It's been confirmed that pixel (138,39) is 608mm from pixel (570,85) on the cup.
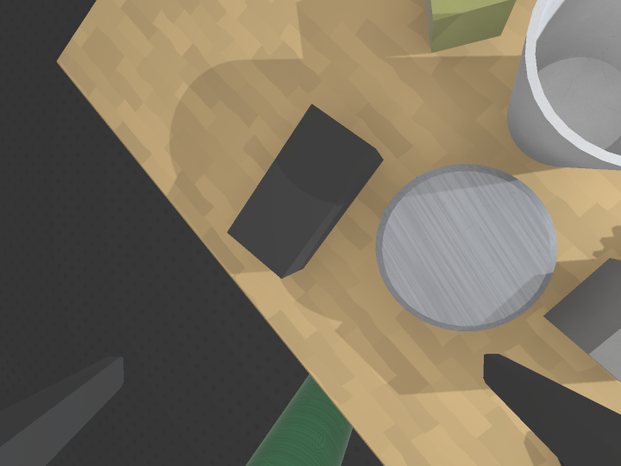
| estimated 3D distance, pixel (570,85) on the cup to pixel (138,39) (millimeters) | 608 |
